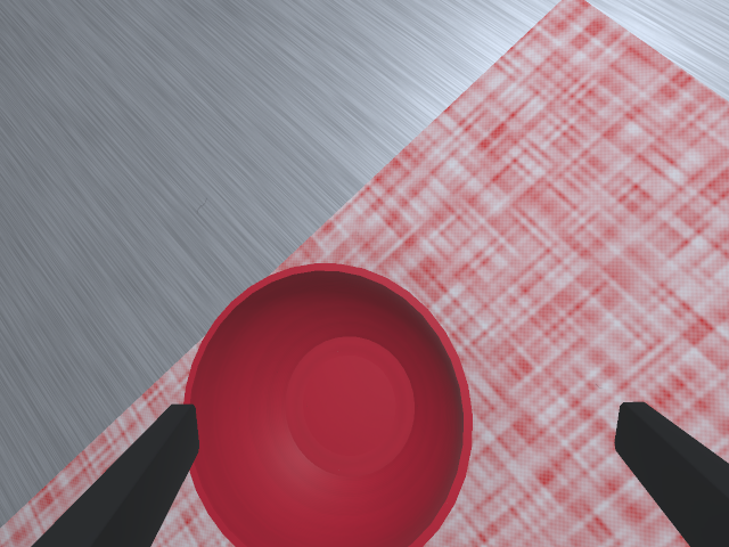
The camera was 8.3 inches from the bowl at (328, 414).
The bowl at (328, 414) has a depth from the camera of 8.3 inches.
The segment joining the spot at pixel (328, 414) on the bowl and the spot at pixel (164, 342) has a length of 3.9 inches.
